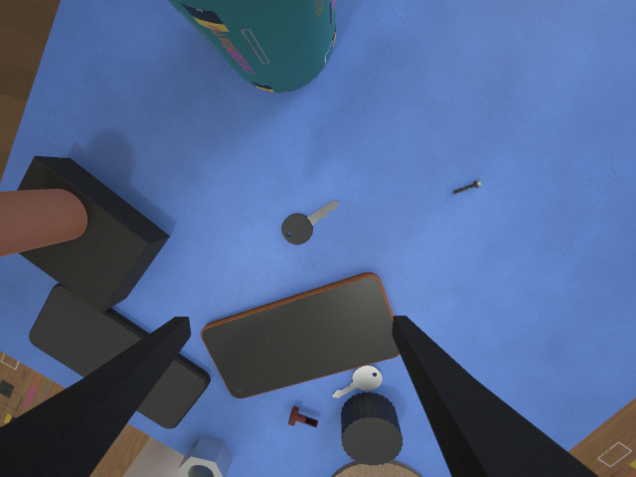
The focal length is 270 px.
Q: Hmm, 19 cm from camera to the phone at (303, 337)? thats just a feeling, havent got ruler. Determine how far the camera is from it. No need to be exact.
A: 21 cm.
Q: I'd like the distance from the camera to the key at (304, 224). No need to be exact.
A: 20 cm.
